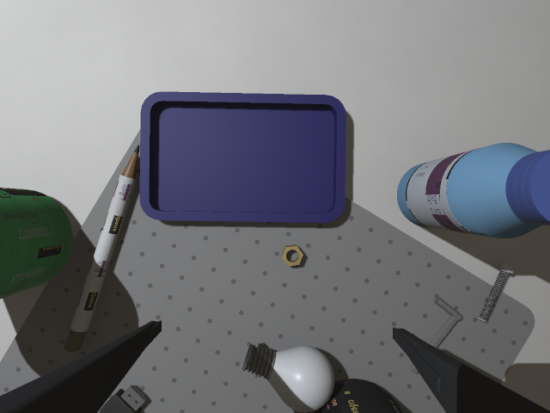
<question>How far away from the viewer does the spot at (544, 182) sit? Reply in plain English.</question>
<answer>Around 12 cm.</answer>
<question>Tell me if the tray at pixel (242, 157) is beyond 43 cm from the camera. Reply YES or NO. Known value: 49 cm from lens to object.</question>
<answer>YES</answer>
